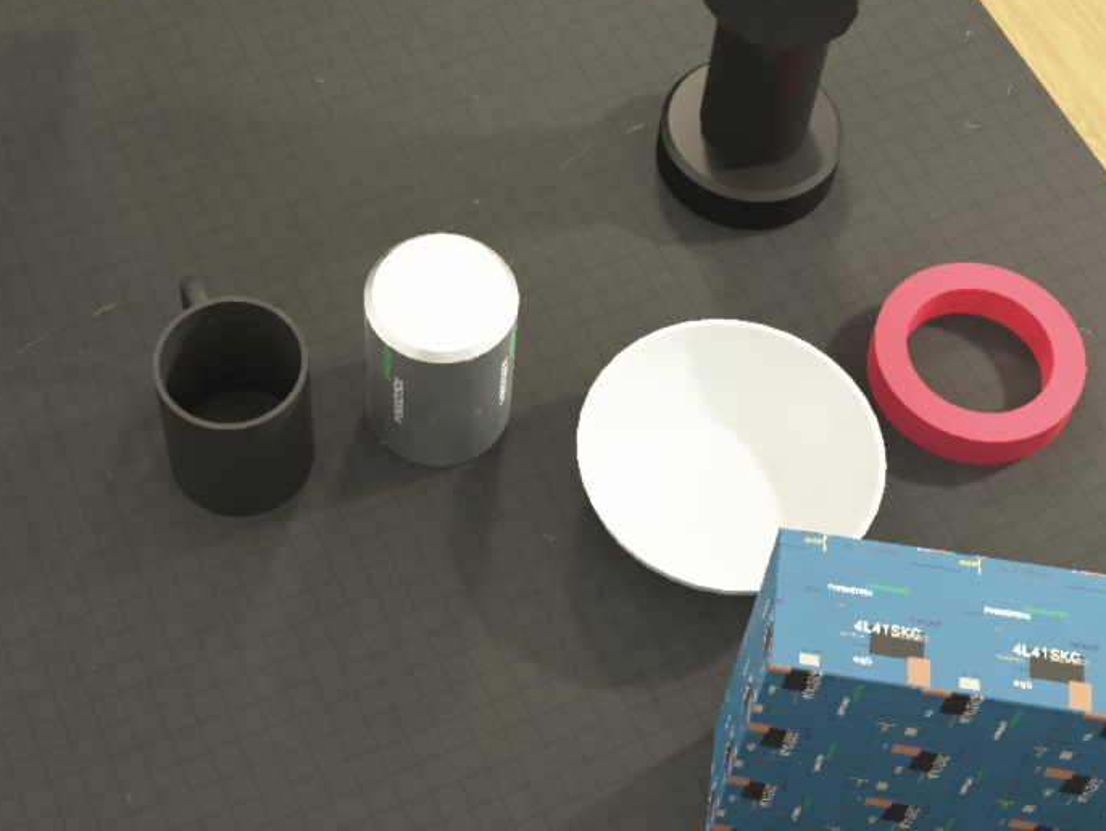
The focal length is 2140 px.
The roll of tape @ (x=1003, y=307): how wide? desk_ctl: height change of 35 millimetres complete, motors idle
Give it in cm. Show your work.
Depth ≈ 110.2 cm
Edges: (879, 315), (1069, 411)
Size in the image = √((1069 − 879)² + (411 − 315)²) = 213 px
Actual size = depth × size in the image / focal length = 110.2 × 213 / 2140 = 11.0 cm
